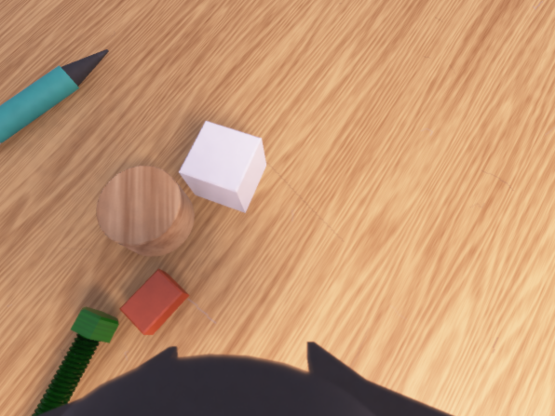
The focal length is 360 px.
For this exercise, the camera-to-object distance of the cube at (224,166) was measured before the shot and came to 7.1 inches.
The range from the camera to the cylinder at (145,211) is 7.1 inches.
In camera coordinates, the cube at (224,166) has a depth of 7.1 inches.
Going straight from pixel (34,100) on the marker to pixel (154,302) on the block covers 6 inches.
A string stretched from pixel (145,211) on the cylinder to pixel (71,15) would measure 7.5 inches.
